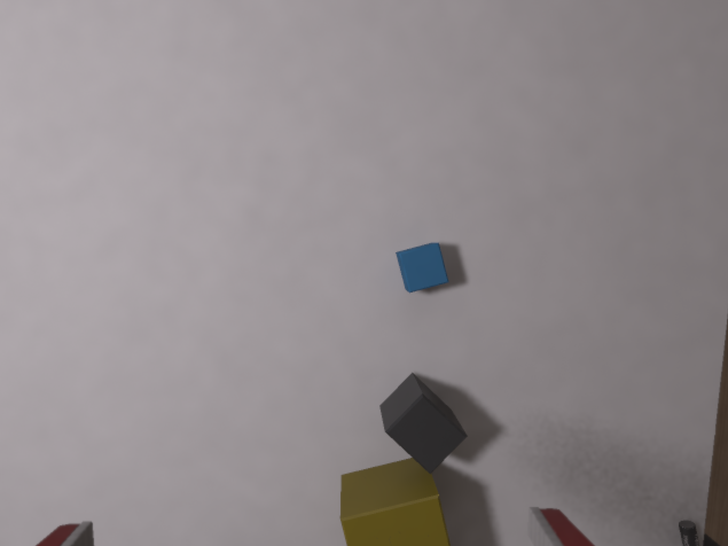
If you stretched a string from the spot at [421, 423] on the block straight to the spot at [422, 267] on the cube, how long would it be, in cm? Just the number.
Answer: 9.6
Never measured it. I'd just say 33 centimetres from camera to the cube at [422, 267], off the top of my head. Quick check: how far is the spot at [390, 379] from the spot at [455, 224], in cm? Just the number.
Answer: 11.6
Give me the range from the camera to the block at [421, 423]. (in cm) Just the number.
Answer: 31.4
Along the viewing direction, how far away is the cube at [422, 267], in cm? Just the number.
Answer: 33.4
